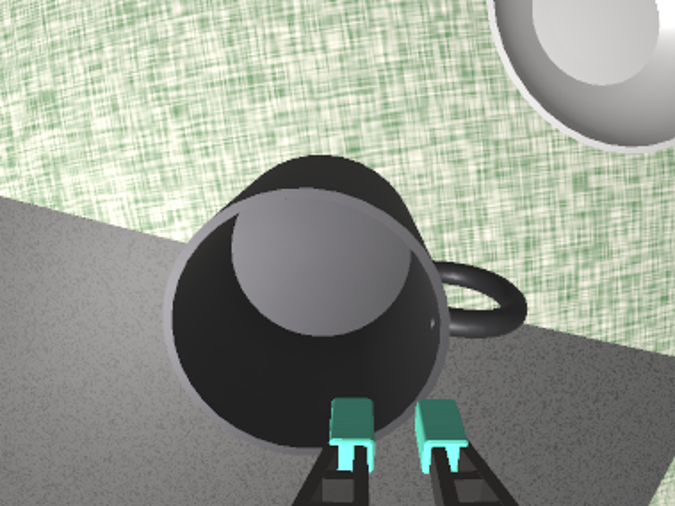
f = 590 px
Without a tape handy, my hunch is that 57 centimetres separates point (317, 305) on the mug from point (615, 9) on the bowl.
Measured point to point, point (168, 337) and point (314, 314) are 10.8 centimetres apart.
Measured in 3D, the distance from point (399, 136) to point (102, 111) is 14.1 centimetres.
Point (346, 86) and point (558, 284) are 13.9 centimetres apart.
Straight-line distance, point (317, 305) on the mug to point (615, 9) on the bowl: 19.9 centimetres.
